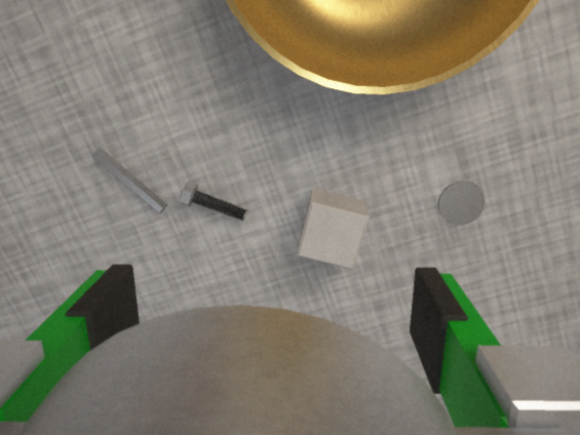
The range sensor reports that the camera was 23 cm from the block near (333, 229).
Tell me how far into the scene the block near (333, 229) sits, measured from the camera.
23 cm.

